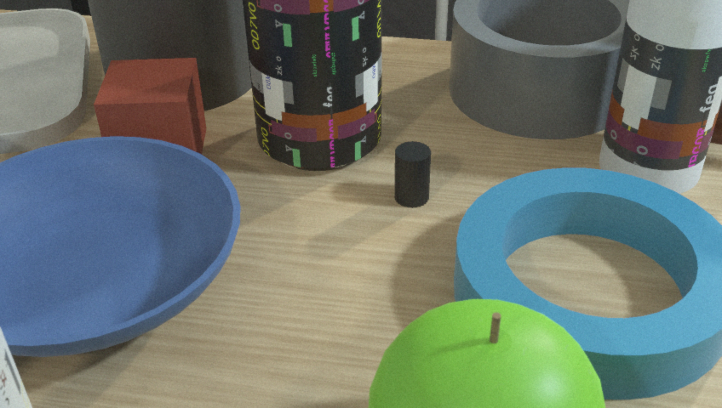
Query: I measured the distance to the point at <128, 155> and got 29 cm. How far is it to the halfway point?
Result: 14.5 cm
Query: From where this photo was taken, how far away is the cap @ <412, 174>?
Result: 28.5 cm
